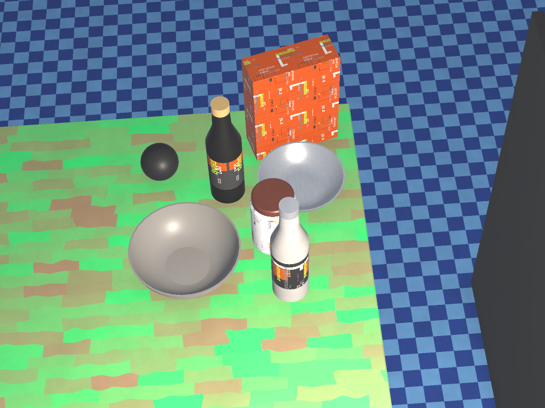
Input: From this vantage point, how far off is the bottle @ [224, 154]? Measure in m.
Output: 1.85 m.
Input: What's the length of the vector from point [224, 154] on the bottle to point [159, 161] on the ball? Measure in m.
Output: 0.15 m.
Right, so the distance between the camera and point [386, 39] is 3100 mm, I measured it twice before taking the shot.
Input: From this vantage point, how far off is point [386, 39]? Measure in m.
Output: 3.1 m.
